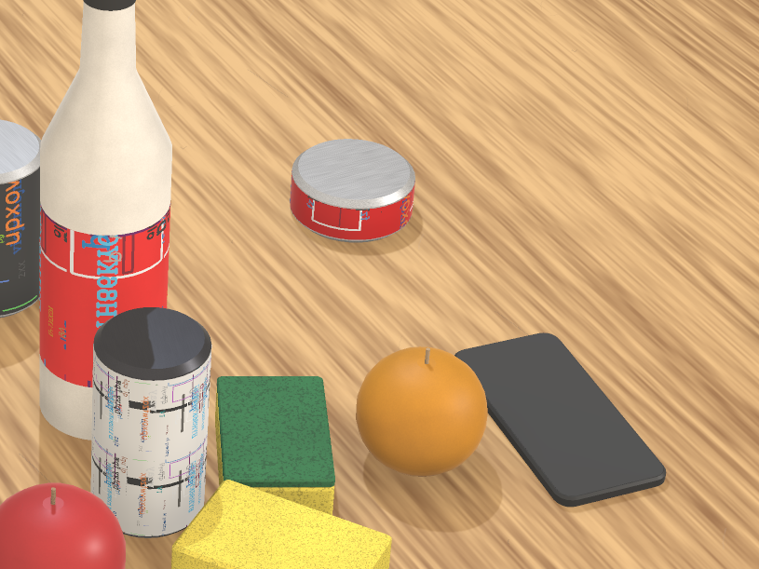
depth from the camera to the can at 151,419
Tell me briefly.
Somewhere near 1.43 metres.
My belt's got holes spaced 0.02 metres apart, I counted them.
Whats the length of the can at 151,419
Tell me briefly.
It measures roughly 0.13 metres.
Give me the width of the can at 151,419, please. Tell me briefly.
Around 0.06 metres across.
